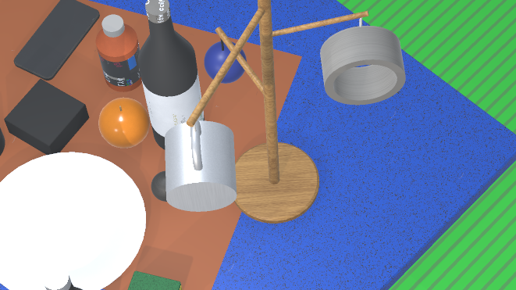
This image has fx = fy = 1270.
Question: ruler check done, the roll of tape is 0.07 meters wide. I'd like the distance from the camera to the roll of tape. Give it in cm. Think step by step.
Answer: Real size = 7.0 cm (your figure)
Endpoints: (323, 70), (402, 59)
Size in the image = √((402 − 323)² + (70 − 59)²) = 80 px
Distance from the camera = focal length × real size ÷ size in the image = 1270 × 7.0 ÷ 80 = 111.1 cm
